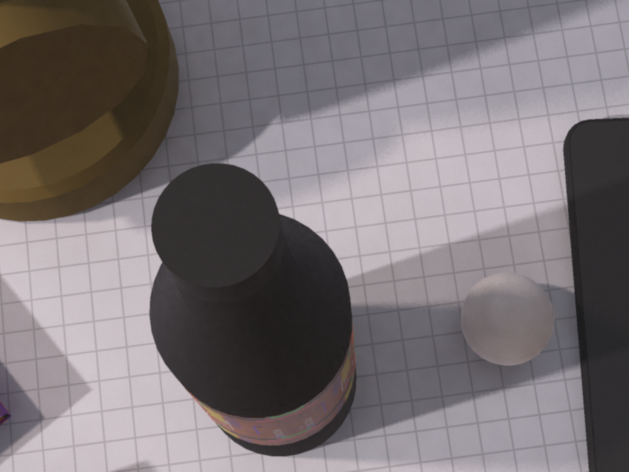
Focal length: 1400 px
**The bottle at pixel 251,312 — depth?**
About 353 millimeters

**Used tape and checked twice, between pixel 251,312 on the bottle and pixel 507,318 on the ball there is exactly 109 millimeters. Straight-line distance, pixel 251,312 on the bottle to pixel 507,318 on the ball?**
109 millimeters

